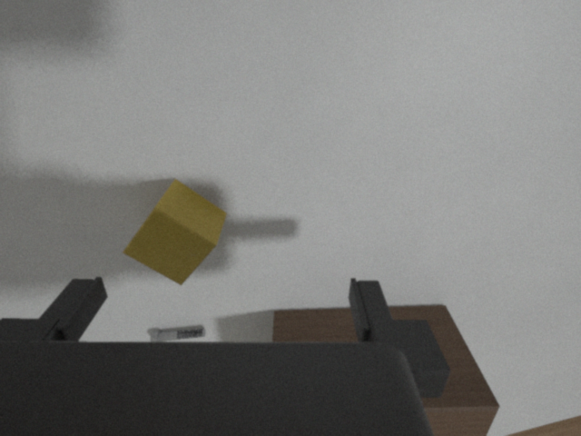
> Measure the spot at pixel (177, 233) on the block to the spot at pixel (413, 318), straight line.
15.1 centimetres
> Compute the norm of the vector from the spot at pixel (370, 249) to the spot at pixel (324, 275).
3.3 centimetres
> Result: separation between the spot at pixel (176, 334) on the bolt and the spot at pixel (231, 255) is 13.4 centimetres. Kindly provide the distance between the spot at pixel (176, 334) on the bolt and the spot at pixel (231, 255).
13.4 centimetres
